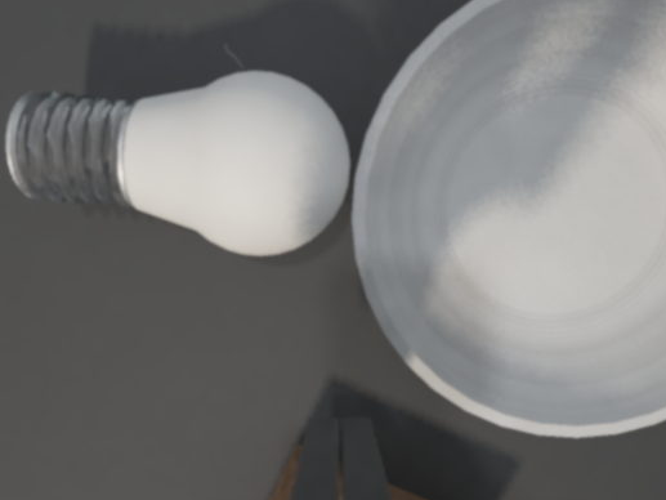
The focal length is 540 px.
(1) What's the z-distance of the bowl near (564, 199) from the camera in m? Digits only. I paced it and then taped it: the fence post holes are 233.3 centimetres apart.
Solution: 0.147
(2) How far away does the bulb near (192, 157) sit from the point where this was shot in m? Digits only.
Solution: 0.111
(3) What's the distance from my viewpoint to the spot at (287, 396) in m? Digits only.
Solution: 0.16
